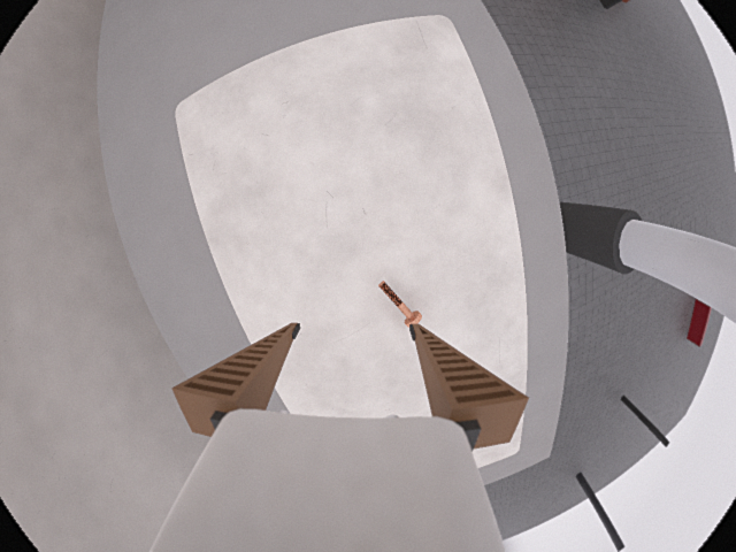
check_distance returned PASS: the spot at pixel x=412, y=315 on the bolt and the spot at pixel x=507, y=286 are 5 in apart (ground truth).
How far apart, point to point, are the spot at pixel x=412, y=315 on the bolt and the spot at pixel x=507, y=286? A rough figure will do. 5 in
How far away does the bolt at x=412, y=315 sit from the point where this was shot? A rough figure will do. ~11 in
